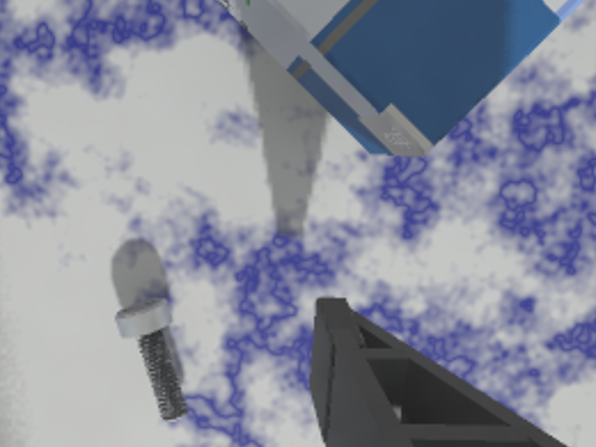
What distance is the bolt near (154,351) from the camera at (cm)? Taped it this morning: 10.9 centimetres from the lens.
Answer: The depth is 10.9 centimetres.
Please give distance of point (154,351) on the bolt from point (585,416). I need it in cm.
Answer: 6.8 centimetres
